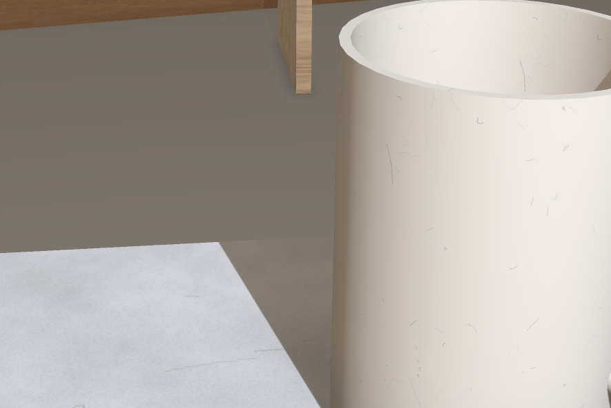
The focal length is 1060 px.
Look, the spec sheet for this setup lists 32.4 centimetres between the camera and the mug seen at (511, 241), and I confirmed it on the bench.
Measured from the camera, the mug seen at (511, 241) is 32.4 centimetres away.
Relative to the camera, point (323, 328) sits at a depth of 47.3 centimetres.
